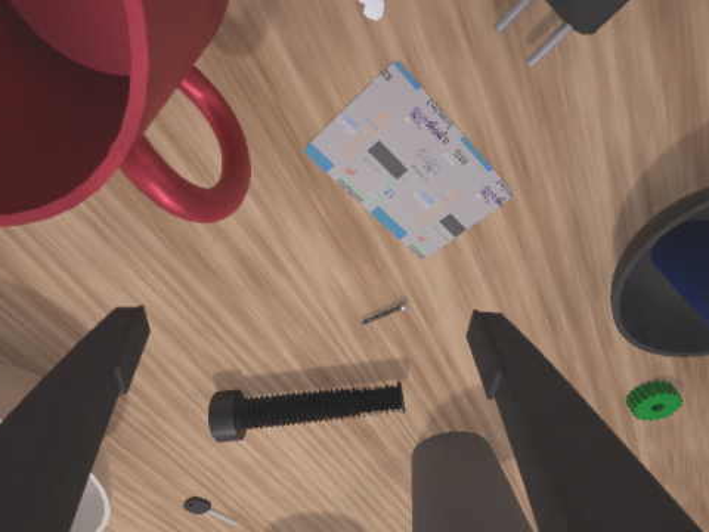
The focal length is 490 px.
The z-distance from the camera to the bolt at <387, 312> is 0.273 metres.
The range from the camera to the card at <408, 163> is 0.224 metres.
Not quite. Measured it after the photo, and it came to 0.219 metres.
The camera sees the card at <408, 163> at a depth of 0.219 metres.
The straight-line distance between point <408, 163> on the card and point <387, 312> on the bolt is 0.086 metres.
